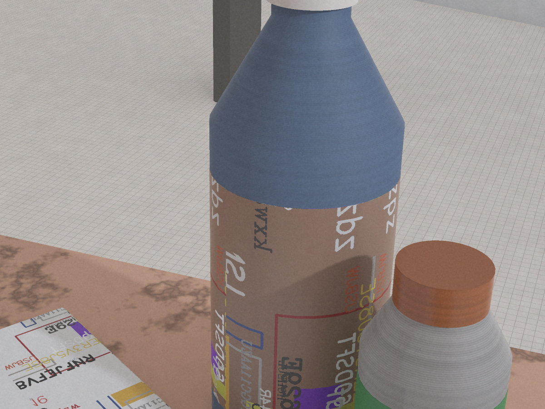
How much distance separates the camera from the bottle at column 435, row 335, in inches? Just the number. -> 11
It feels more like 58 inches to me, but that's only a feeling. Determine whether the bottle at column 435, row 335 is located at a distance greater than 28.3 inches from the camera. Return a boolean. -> false
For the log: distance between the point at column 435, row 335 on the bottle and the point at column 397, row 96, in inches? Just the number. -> 104.8
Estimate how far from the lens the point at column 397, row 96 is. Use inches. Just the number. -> 113.9
